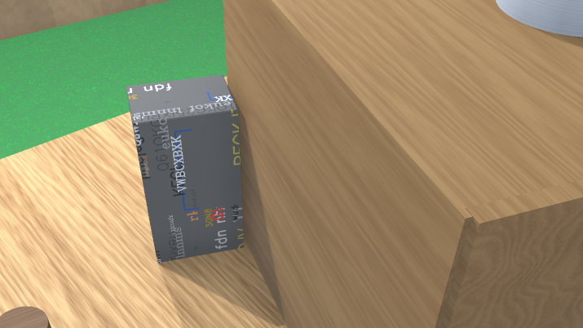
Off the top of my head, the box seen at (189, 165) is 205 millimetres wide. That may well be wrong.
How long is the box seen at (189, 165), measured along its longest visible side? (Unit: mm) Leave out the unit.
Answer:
179
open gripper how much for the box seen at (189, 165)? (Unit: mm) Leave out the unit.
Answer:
92
